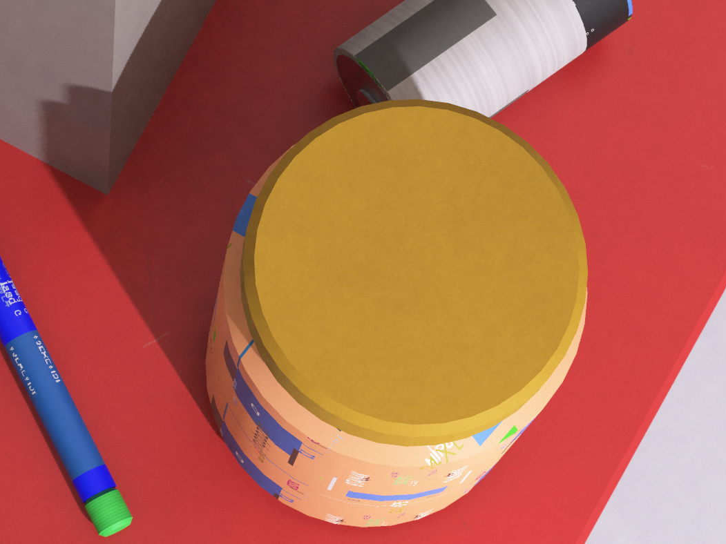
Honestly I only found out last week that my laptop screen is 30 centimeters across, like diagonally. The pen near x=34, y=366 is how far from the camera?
67 centimeters
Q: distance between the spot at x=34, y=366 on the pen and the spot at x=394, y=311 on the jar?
12 centimeters
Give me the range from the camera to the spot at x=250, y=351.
59 centimeters
